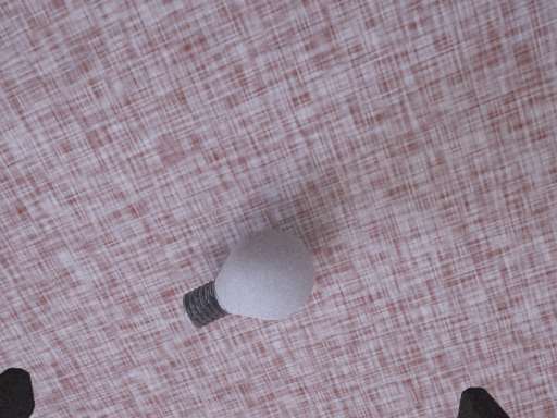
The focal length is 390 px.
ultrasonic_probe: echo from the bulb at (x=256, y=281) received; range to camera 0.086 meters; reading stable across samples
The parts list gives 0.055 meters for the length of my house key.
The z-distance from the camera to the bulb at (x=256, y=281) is 0.086 meters.
